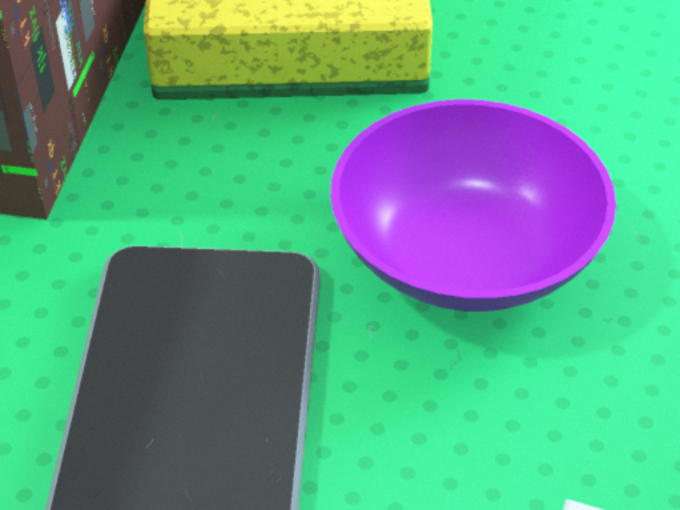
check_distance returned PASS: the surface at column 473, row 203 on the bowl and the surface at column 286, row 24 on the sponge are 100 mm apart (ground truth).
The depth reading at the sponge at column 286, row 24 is 531 mm.
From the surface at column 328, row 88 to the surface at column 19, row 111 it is 132 mm.
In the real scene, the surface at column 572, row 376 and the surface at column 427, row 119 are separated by 112 mm, point to point.
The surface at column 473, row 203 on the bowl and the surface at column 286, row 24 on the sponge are 100 mm apart.
